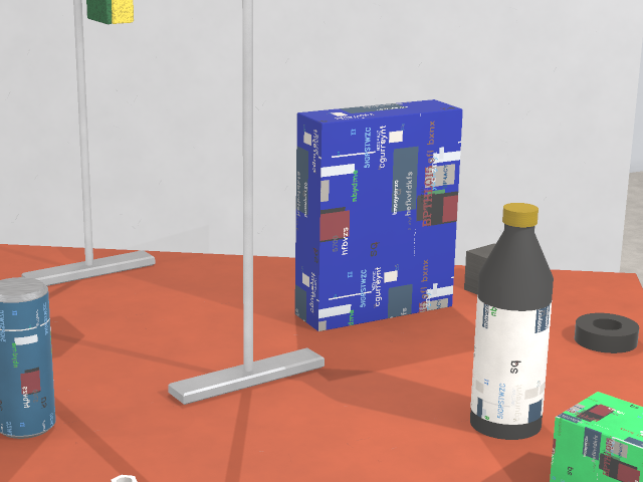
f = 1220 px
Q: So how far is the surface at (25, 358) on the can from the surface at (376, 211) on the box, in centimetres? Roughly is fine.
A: roughly 43 centimetres
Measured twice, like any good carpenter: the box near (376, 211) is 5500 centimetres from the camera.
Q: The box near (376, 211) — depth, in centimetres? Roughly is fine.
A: Roughly 130 centimetres. The 5500 centimetres figure must have the wrong number or unit.
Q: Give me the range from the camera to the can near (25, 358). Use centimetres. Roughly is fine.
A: roughly 104 centimetres
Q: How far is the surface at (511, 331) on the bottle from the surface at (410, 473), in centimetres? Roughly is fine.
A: roughly 15 centimetres
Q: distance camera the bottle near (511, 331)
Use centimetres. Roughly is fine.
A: roughly 105 centimetres
